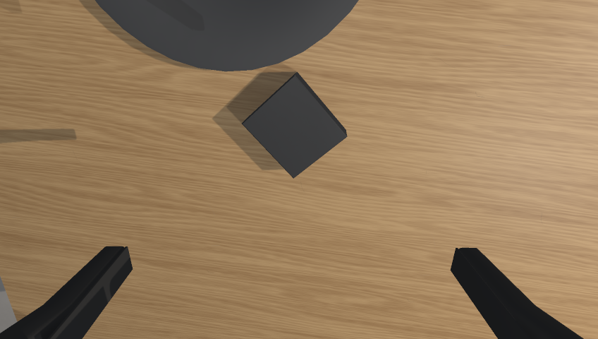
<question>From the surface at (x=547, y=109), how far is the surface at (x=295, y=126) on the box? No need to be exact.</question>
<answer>~20 centimeters.</answer>
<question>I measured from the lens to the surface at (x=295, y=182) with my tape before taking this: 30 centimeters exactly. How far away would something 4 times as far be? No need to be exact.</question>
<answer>120 centimeters.</answer>
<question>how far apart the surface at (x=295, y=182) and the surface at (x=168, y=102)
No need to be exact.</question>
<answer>~14 centimeters.</answer>
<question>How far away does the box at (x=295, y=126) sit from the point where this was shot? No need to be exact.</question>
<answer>~25 centimeters.</answer>
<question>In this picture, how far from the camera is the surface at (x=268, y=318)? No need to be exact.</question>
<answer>~38 centimeters.</answer>
